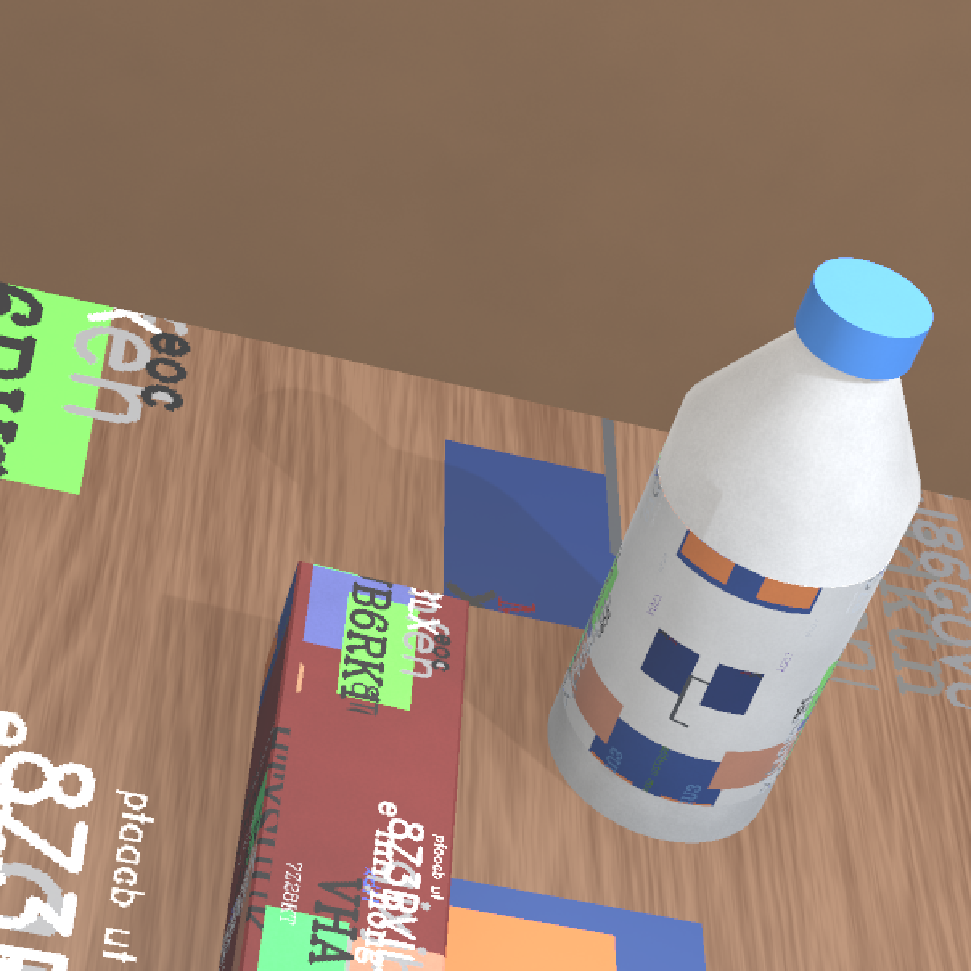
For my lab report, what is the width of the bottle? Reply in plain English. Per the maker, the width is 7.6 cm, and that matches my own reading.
For the bottle, the width is 7.6 cm.

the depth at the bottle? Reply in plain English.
The camera is separated from the bottle by 75.2 cm.

